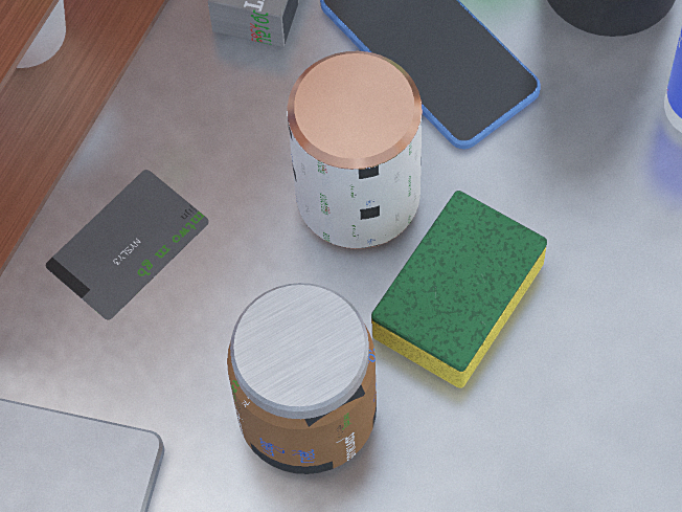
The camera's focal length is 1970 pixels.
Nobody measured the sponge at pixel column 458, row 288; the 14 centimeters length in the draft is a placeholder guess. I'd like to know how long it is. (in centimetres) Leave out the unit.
9.9
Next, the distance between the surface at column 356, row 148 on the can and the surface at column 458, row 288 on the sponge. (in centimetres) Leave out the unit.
10.8
